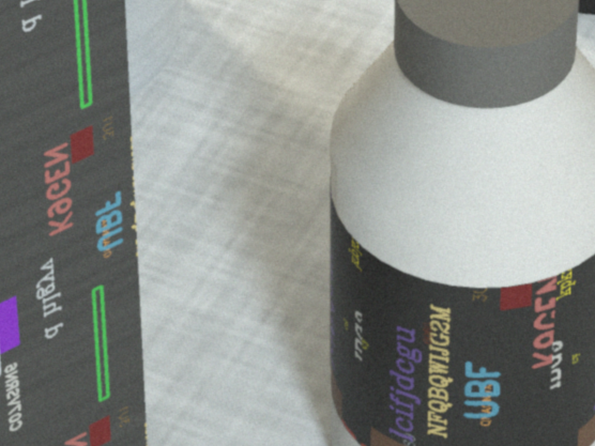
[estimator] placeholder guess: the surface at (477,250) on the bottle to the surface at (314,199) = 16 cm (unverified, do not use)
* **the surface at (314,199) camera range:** 74 cm
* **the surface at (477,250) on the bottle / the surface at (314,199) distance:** 11.8 cm
